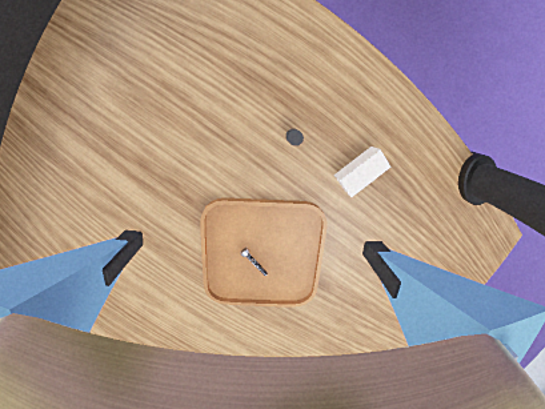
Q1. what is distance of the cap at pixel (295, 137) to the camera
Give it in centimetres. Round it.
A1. ~35 cm

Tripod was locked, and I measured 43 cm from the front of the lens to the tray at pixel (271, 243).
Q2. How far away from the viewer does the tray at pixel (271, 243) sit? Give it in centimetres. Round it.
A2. 43 cm

